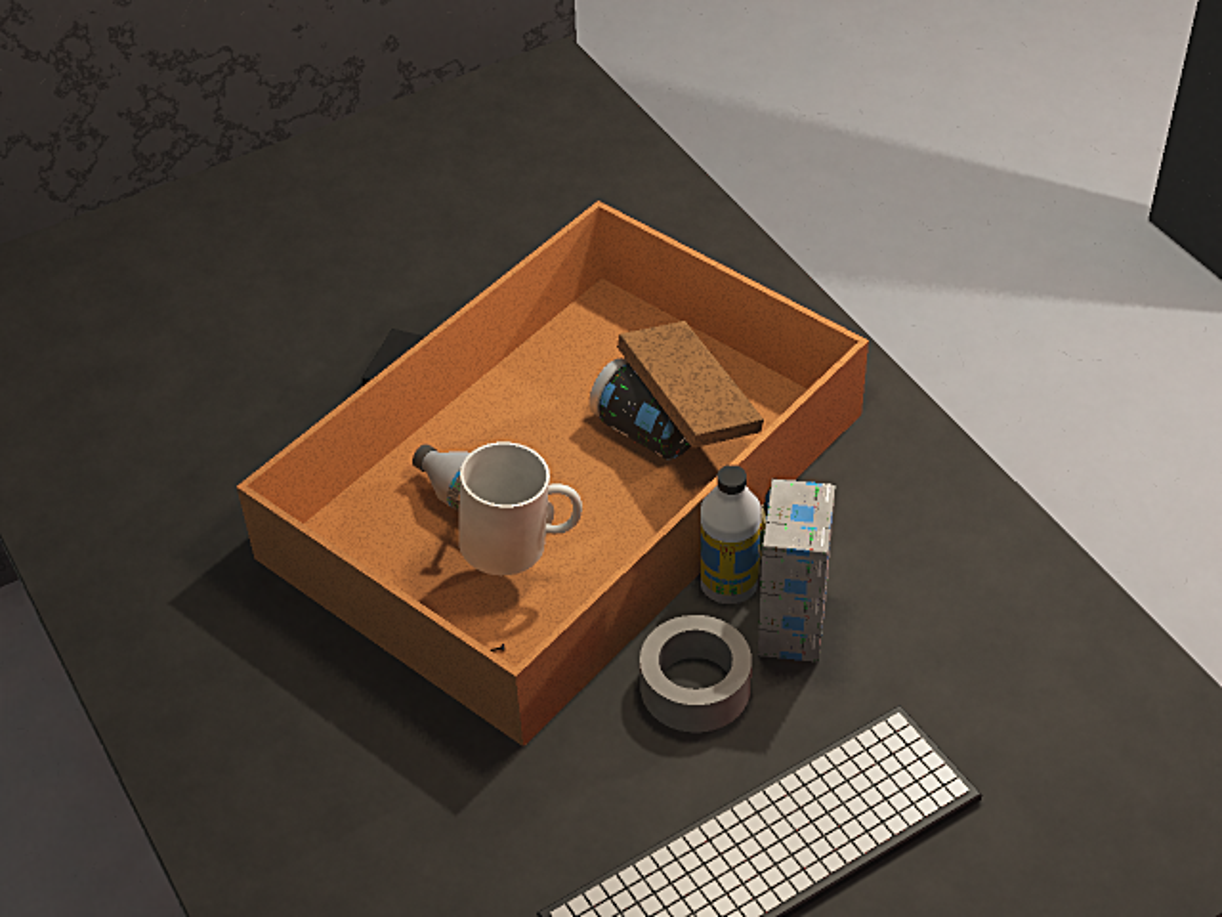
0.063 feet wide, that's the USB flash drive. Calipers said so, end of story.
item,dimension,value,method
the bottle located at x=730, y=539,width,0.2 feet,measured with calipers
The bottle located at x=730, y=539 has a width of 0.2 feet.
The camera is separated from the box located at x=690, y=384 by 7.3 feet.
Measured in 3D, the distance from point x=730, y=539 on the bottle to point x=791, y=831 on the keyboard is 1 foot.
